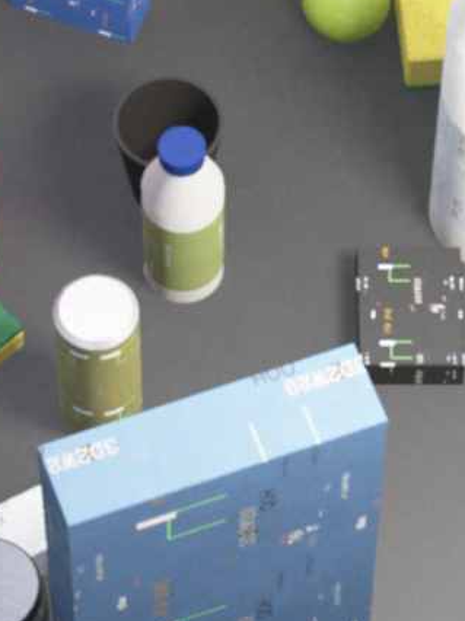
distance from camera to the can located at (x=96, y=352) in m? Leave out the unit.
2.28
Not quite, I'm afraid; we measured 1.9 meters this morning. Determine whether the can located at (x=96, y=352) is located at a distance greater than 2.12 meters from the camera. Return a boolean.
False
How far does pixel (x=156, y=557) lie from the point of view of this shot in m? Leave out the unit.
1.75
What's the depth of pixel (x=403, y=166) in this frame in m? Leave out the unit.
2.08
